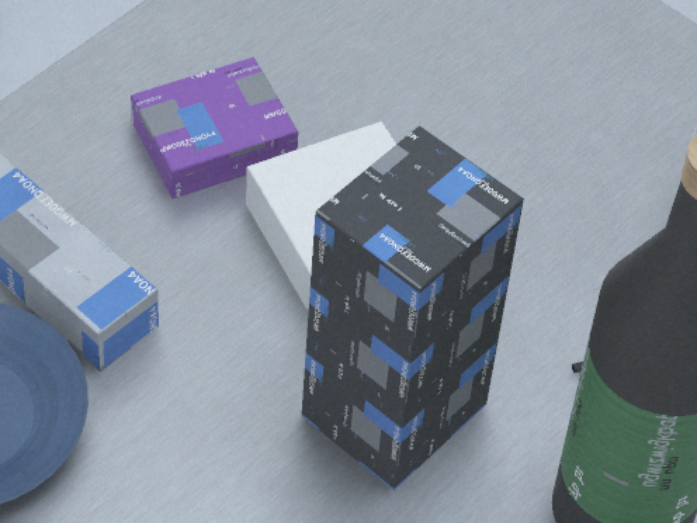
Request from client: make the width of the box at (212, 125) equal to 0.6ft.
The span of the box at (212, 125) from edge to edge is 0.3ft.
